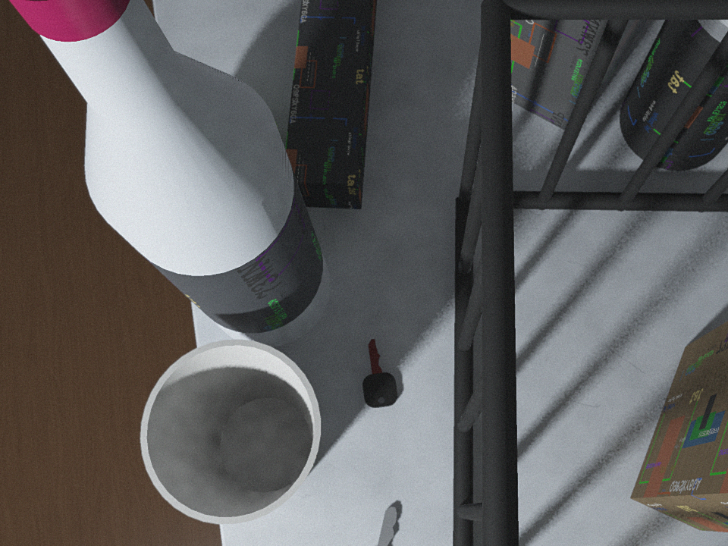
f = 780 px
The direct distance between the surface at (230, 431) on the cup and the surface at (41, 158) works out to 95.6 centimeters.
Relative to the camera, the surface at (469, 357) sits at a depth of 44.5 centimeters.
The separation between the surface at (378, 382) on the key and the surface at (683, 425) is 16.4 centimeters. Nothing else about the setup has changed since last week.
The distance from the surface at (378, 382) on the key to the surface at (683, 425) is 16.4 centimeters.
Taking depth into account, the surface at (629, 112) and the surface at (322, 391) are 24.6 centimeters apart.
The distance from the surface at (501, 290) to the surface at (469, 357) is 19.4 centimeters.
